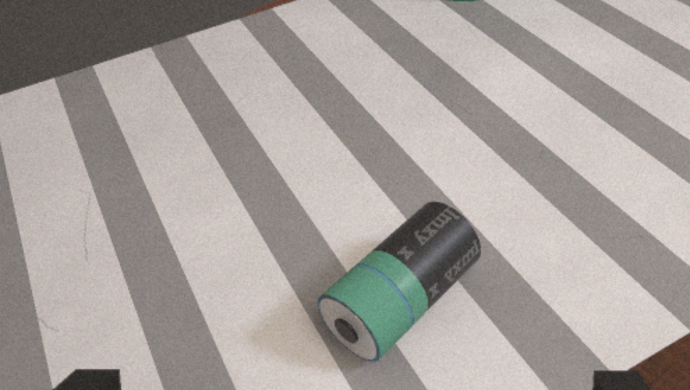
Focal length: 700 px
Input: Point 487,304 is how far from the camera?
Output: 22.4 centimetres
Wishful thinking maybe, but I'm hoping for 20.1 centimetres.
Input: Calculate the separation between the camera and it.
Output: 22.4 centimetres
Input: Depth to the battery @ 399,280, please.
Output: 20.6 centimetres
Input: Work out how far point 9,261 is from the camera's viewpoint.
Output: 27.4 centimetres
